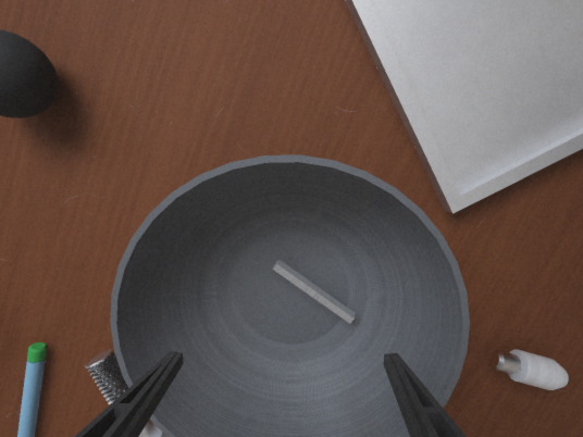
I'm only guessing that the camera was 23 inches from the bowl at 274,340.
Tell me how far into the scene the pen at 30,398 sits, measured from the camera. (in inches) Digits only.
8.5
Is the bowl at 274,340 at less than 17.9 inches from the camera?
Yes.
